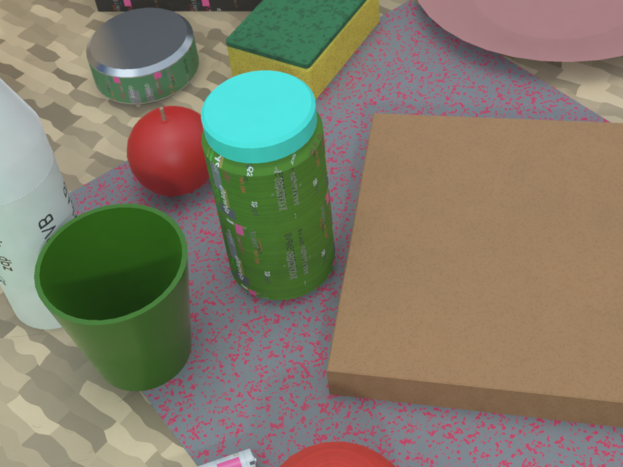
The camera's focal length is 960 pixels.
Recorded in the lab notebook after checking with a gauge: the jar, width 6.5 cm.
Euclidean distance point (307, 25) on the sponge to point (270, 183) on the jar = 23.8 cm
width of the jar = 6.5 cm
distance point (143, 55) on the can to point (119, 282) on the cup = 21.6 cm
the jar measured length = 14.1 cm
